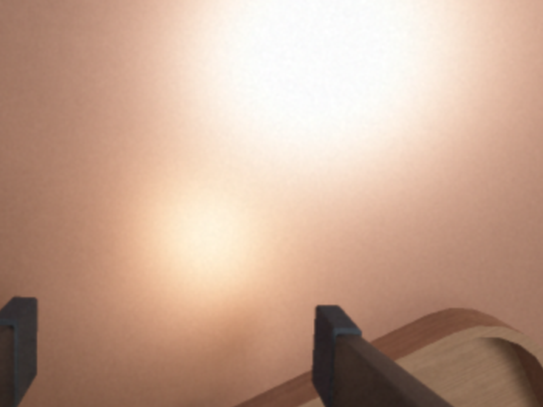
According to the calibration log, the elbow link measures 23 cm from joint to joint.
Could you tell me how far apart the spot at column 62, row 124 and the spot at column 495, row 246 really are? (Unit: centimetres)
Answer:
roughly 20.4 centimeters
